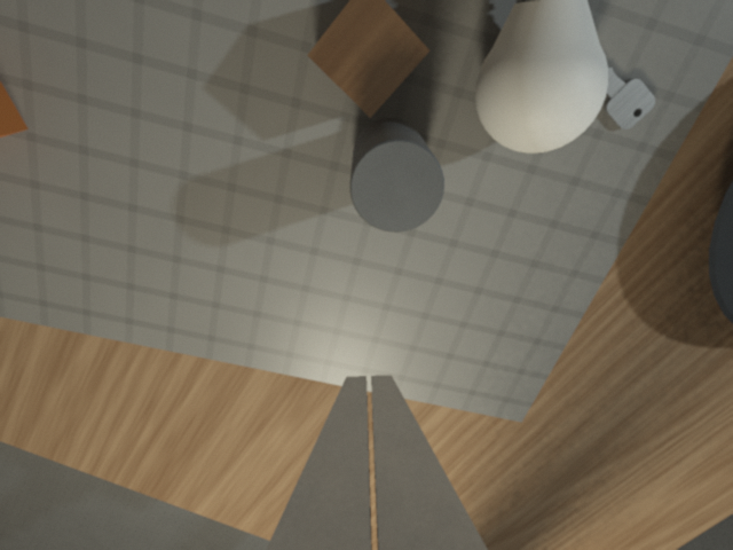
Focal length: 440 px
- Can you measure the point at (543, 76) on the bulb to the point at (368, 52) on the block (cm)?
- 6.5 centimetres
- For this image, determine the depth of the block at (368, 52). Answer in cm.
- 16.9 centimetres
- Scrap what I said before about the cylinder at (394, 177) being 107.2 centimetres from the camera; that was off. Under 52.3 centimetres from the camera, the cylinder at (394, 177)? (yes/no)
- yes
